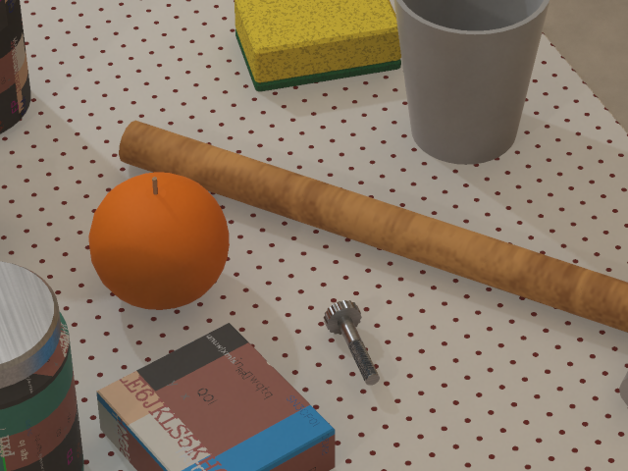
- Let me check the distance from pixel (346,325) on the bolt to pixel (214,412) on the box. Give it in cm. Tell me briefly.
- About 10 cm, straight-line.
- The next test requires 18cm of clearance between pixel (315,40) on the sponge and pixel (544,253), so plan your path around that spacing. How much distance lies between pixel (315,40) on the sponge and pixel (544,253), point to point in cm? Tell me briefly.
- 19.4 cm or so.
